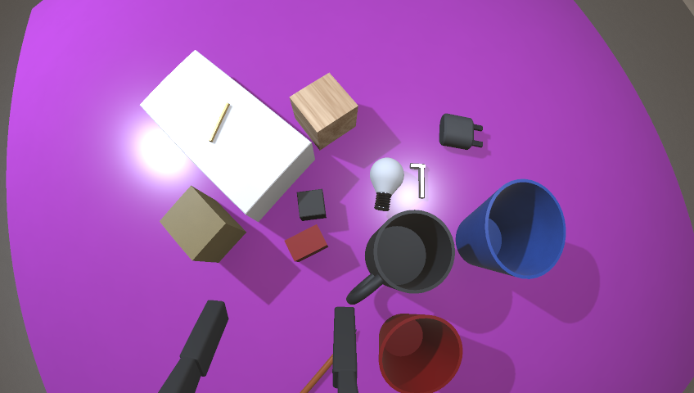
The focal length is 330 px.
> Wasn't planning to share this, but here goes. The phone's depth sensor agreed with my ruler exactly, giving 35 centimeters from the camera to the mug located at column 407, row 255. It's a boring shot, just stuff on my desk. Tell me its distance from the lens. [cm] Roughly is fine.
35
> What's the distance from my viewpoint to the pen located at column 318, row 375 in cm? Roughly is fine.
32
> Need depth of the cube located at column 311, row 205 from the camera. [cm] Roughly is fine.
34
